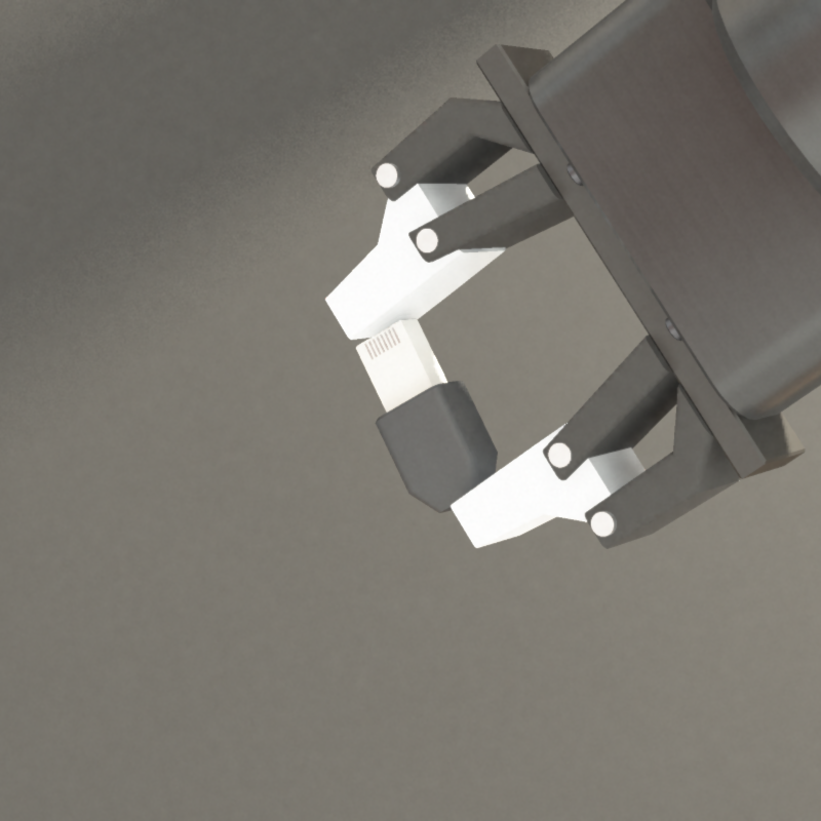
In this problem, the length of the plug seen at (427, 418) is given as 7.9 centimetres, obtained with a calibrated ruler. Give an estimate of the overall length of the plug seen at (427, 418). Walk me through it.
True size: about 7.9 cm, as given
No estimate is needed, so the answer is 7.9 cm.
